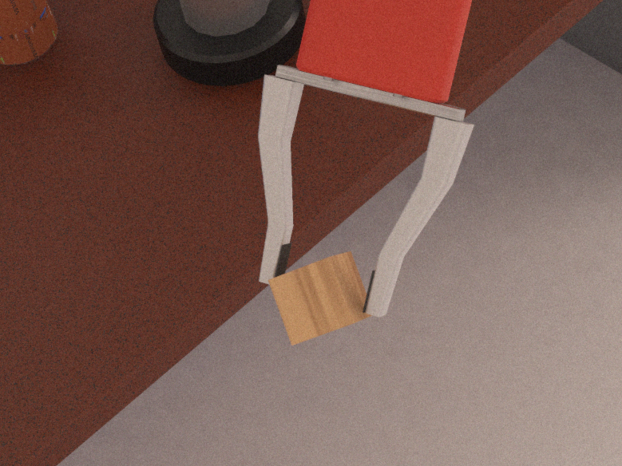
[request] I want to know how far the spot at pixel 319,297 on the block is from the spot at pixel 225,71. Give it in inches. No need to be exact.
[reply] around 19in
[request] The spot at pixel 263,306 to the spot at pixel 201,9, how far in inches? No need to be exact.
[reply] around 27in
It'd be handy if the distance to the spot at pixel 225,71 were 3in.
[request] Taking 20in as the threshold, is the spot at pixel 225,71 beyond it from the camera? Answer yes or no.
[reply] yes
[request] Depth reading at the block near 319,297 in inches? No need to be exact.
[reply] around 24in
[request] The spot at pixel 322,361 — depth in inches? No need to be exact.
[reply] around 64in
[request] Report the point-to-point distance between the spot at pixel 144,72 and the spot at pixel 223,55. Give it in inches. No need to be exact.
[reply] around 3in
